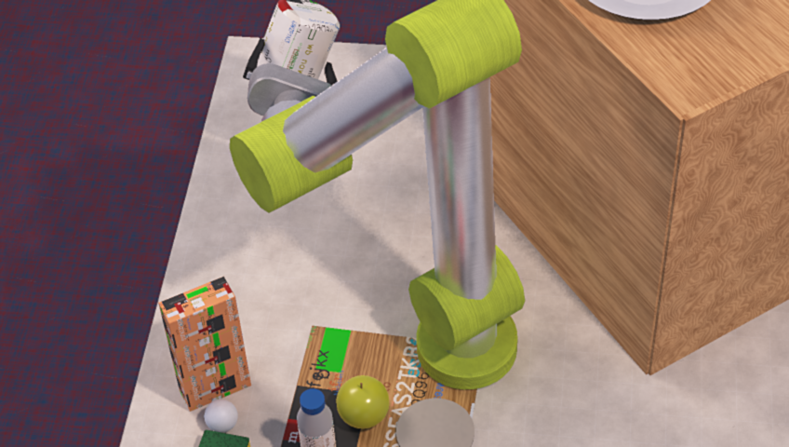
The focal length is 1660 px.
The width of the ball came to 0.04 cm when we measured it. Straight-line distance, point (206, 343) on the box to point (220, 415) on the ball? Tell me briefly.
Estimated: 0.1 meters.
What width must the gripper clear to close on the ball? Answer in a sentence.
It looks closer to 0.04 meters, so I'd double-check that 0.04 cm.
